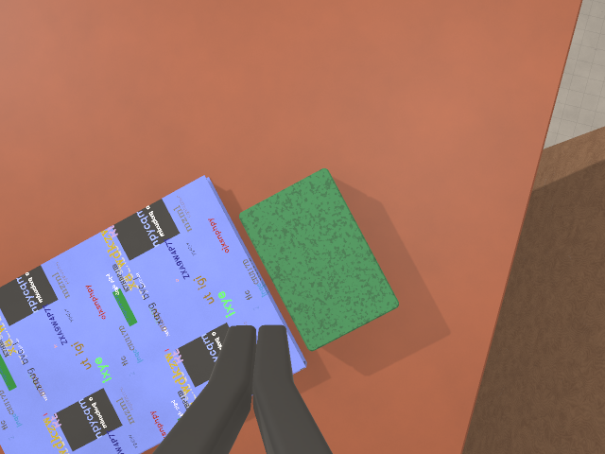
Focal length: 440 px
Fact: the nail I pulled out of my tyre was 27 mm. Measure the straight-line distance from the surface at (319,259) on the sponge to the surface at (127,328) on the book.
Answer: approximately 149 mm
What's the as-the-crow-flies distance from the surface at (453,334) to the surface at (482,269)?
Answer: approximately 52 mm
